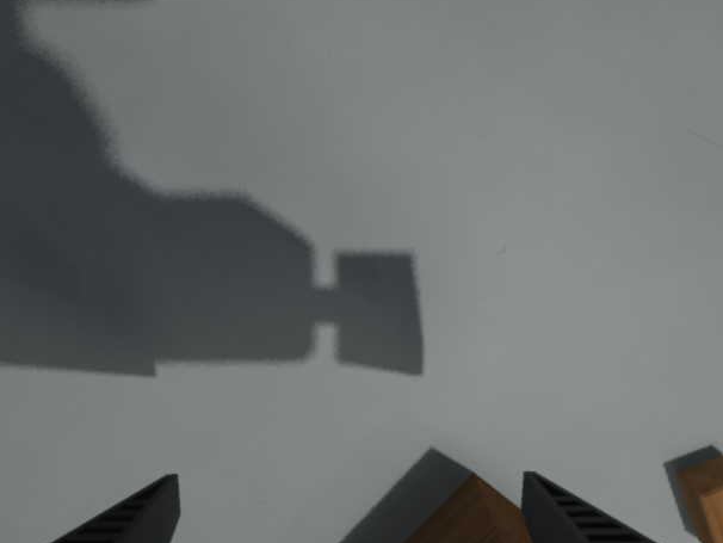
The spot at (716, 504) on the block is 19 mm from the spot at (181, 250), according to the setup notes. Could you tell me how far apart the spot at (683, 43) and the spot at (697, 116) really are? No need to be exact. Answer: 2 cm
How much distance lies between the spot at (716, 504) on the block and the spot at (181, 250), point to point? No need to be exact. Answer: Roughly 19 cm. The 19 mm figure must have the wrong number or unit.
